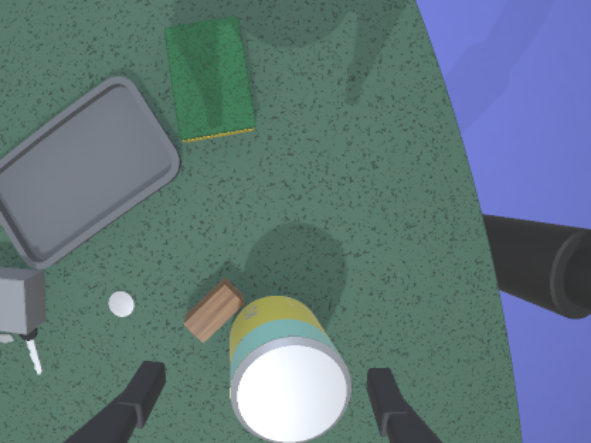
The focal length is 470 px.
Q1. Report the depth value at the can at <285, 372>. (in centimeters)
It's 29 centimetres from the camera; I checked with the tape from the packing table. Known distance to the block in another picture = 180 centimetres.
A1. 29

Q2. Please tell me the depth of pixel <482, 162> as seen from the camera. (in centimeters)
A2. 141.5

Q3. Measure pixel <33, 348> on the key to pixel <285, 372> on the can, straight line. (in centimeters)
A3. 25.4

